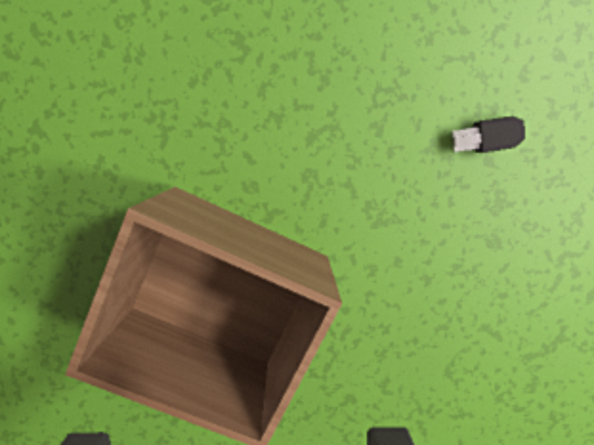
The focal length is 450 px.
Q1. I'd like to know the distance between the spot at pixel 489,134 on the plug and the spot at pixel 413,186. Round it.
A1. 5 cm

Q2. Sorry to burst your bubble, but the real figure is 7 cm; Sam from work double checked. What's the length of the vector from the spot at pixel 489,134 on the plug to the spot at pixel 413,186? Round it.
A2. 7 cm

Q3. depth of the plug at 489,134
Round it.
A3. 36 cm

